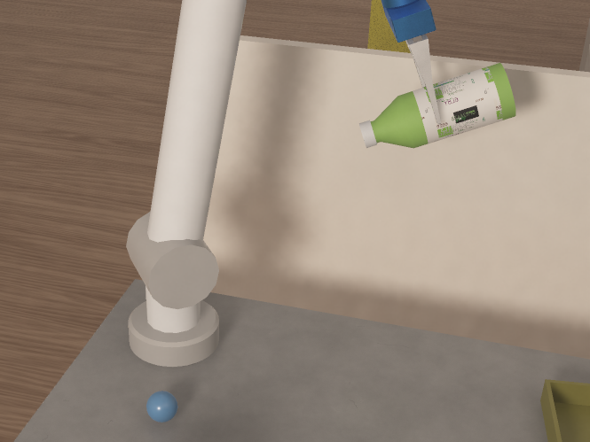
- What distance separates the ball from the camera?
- 98.2 cm.
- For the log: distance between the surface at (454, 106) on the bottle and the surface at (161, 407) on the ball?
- Around 46 cm, point to point.
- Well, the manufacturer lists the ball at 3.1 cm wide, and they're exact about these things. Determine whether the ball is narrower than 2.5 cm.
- No
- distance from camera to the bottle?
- The depth is 105.8 cm.
